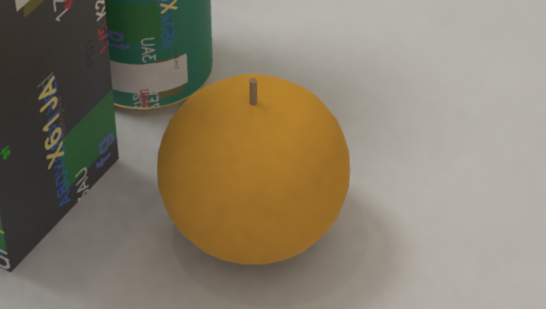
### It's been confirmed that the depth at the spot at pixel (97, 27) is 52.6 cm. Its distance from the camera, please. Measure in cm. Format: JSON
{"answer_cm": 52.6}

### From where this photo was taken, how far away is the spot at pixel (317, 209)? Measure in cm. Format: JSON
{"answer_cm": 50.8}

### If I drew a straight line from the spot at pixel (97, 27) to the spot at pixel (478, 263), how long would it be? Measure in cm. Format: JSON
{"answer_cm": 16}

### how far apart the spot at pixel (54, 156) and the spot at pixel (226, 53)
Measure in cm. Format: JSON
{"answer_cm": 11.5}

